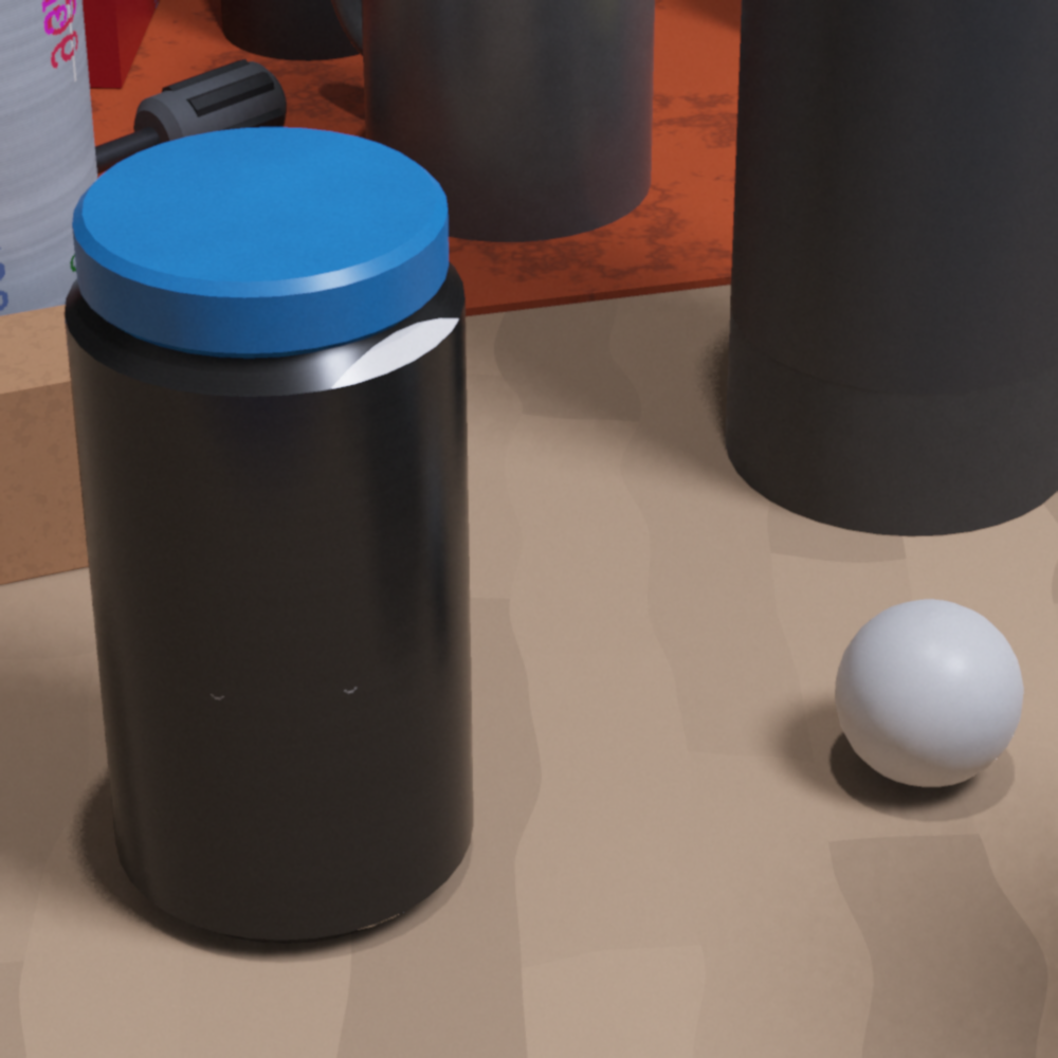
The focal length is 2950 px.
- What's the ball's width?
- 3.9 centimetres
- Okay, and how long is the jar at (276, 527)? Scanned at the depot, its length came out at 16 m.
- It looks closer to 15.9 centimetres, so I'd double-check that 16 m.
